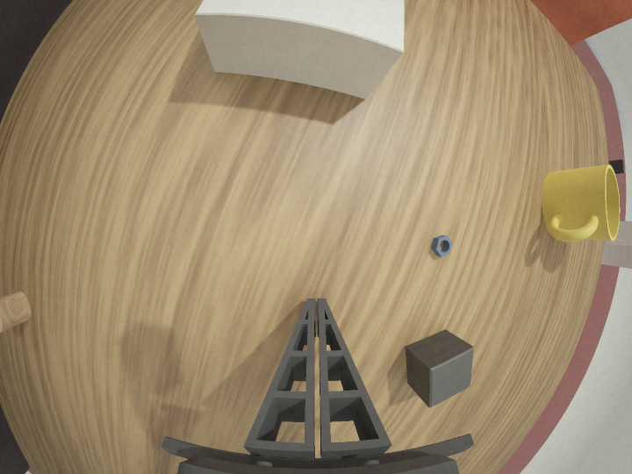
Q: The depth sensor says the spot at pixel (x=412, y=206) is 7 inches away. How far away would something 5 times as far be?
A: 35 inches
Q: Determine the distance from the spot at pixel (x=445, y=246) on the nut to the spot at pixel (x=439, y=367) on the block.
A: 3.6 inches
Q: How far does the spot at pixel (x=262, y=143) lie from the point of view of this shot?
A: 6.2 inches
